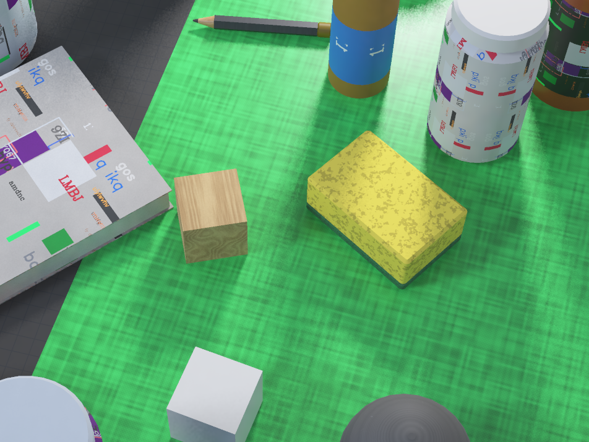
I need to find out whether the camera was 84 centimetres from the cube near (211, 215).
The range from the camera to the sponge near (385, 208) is 79.7 centimetres.
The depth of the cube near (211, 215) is 78.6 centimetres.
